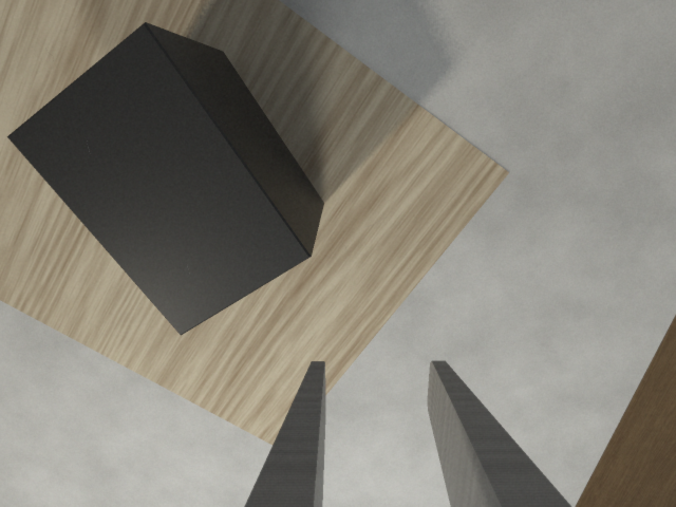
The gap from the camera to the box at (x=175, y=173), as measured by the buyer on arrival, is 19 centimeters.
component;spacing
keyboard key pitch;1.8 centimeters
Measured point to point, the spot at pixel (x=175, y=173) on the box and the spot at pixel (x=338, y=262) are 15.9 centimeters apart.
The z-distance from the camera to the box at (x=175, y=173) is 19 centimeters.
